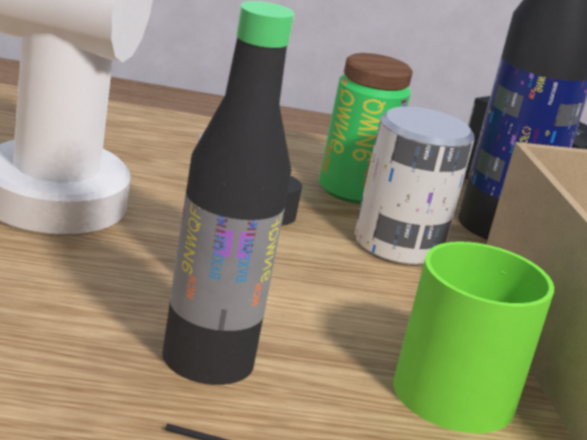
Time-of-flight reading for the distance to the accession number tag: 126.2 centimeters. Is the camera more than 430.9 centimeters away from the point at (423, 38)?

no

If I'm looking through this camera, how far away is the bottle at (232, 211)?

62.8 centimeters

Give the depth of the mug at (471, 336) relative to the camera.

65.5 centimeters

